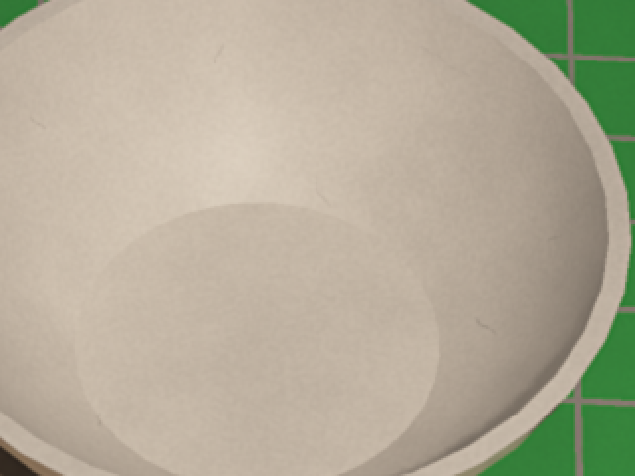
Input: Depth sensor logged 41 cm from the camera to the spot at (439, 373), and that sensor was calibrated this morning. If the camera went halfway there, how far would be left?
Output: 20.5 cm
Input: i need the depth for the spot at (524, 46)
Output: ~41.3 cm
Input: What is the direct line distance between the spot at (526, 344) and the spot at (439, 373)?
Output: ~1.7 cm
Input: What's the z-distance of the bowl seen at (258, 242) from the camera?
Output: ~42.7 cm
